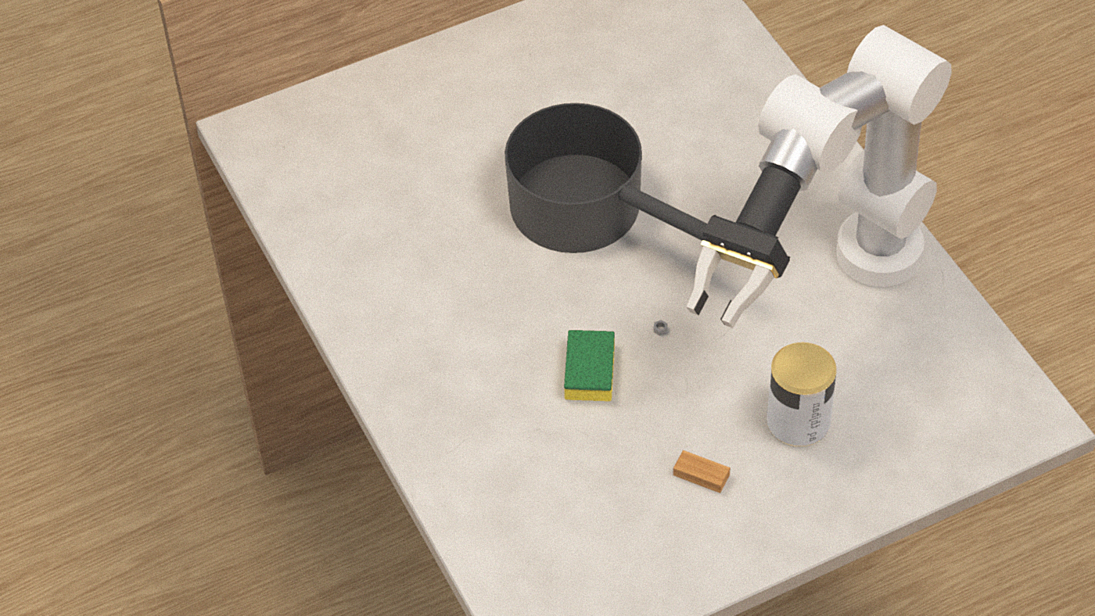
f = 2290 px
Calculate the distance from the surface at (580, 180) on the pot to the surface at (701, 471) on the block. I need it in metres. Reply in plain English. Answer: A string stretched from the surface at (580, 180) on the pot to the surface at (701, 471) on the block would measure 0.48 metres.
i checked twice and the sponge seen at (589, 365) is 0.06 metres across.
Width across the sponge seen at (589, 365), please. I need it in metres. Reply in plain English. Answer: The true width of the sponge seen at (589, 365) is 0.06 metres.
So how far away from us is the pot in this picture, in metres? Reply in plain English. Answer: Measured from the camera, the pot is 3.11 metres away.
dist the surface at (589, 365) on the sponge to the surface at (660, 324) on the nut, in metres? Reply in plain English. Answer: Taking depth into account, the surface at (589, 365) on the sponge and the surface at (660, 324) on the nut are 0.13 metres apart.
